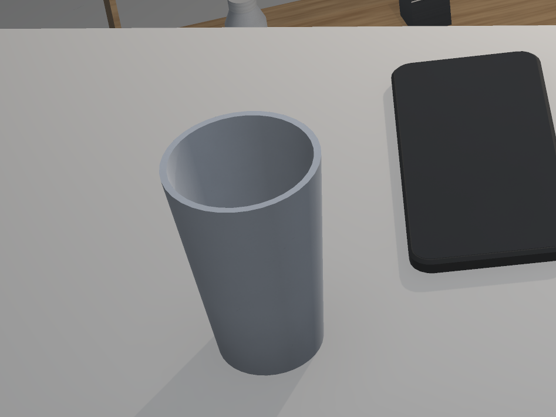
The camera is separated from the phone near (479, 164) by 35.3 in.
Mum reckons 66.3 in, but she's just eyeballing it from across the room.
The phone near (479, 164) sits 35.3 in from the camera.
